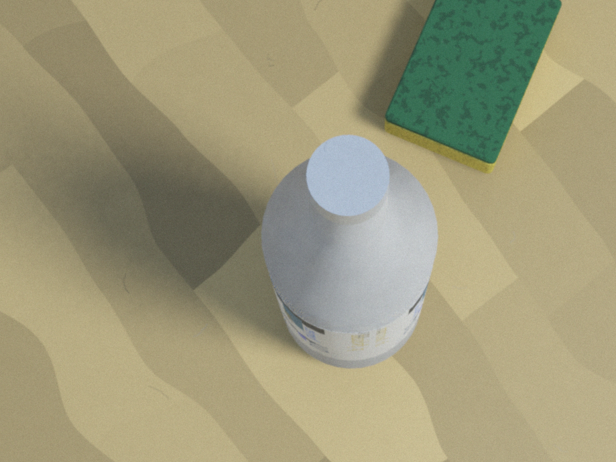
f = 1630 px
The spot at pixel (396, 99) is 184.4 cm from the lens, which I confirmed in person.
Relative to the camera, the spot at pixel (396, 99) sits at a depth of 184.4 cm.
